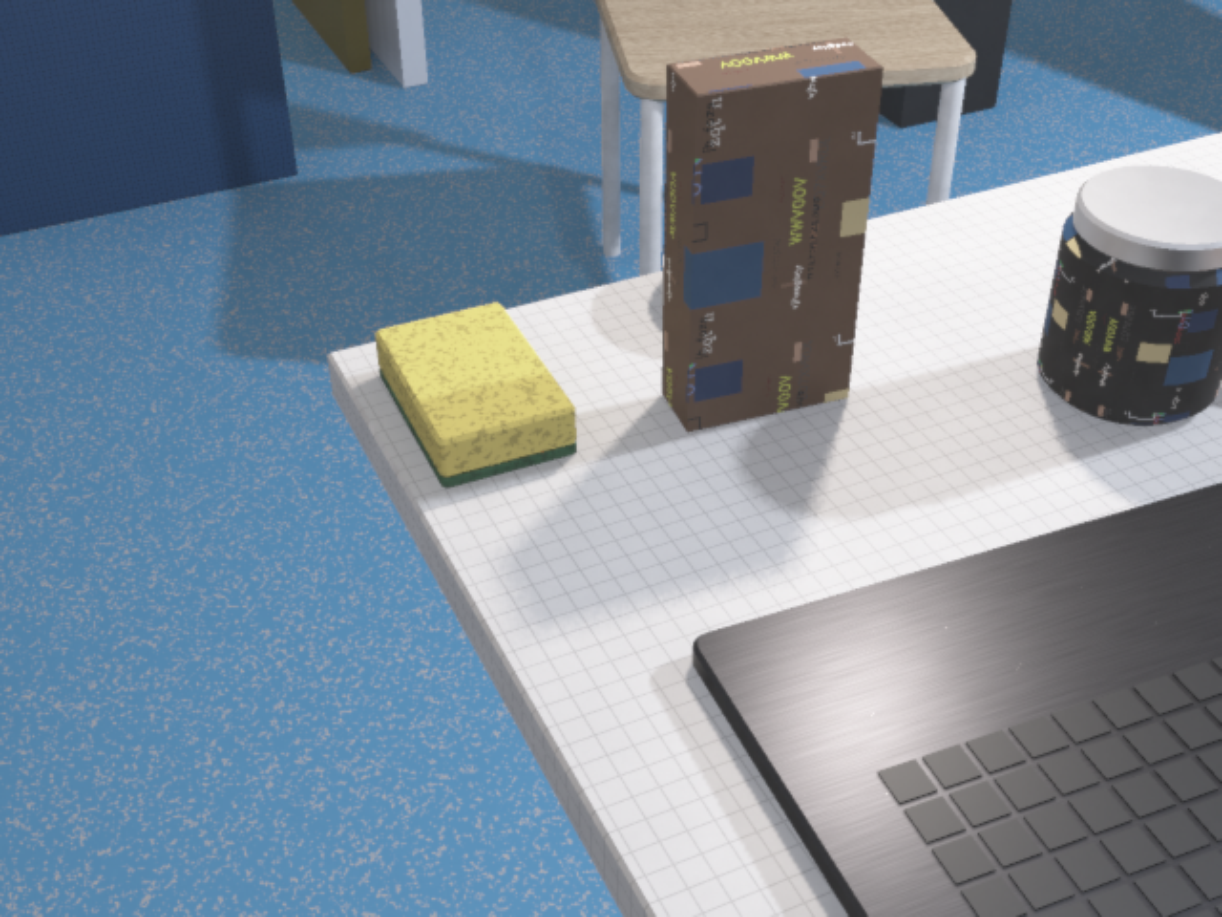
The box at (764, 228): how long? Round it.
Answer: about 7 inches
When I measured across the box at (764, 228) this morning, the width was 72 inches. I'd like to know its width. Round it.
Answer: That 72 inches doesn't fit this picture. I'd estimate 4 inches.
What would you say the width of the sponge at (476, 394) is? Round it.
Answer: about 3 inches
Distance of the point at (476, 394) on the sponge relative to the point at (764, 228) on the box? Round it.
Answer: about 6 inches
